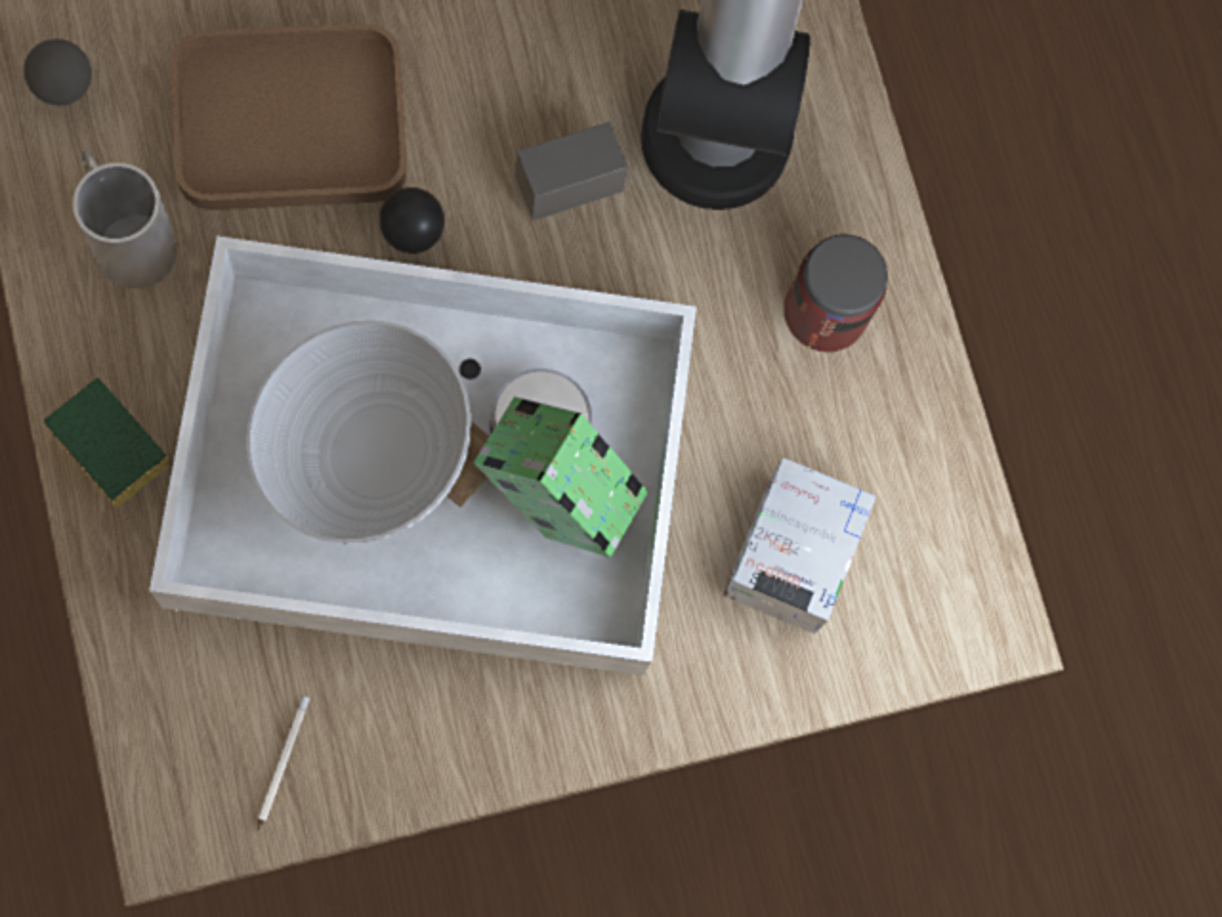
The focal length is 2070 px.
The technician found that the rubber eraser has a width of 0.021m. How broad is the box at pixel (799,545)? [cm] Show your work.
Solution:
Distance ≈ 169.0 cm
Opposite edges: (750, 526), (848, 565)
Size in the image = sqrt((848 - 750)^2 + (565 - 526)^2) = 105 px
Physical size = distance * size in the image / focal length = 169.0 * 105 / 2070 = 8.6 cm
